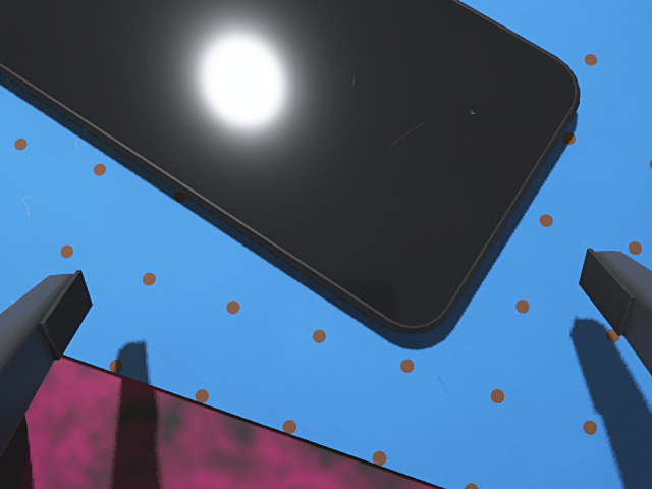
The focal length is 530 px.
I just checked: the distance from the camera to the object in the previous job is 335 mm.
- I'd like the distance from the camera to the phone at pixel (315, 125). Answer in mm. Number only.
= 122
